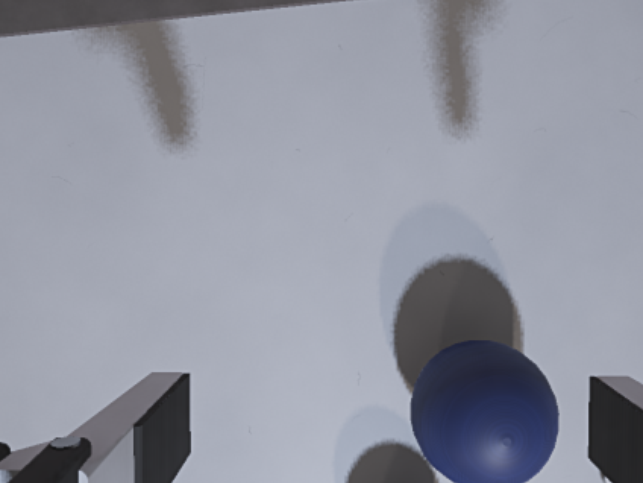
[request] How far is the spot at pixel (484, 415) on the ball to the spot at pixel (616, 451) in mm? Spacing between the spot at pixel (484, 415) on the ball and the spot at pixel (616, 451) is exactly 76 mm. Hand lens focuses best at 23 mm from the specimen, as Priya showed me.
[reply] 76 mm
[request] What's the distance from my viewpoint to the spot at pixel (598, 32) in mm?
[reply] 254 mm
